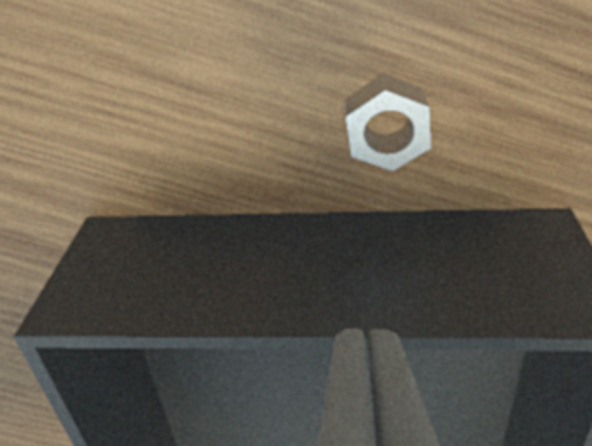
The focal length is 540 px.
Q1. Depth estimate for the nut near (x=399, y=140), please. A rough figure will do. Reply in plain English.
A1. The range from the camera to the nut near (x=399, y=140) is 0.18 m.

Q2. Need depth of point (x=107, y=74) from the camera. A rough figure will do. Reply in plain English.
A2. Measured from the camera, point (x=107, y=74) is 0.18 m away.

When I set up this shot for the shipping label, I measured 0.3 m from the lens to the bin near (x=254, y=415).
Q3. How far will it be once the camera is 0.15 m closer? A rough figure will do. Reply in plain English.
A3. It works out to 0.15 m.

